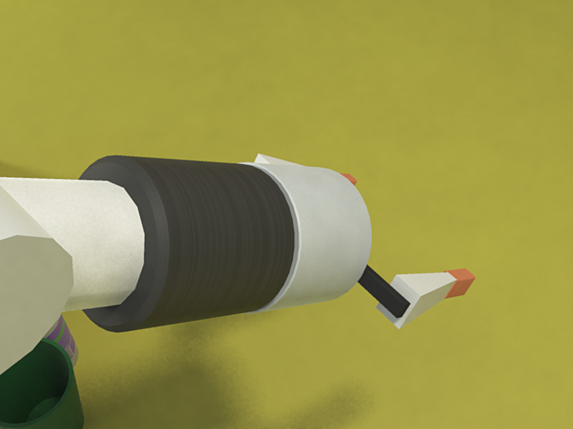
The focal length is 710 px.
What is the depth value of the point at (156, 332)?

about 661 mm

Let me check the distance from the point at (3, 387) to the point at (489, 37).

about 713 mm

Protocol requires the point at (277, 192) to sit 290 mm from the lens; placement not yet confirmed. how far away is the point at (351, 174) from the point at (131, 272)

about 536 mm

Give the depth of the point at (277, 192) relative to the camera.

about 319 mm

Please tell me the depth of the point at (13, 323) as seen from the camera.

about 229 mm

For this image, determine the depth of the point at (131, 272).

about 266 mm

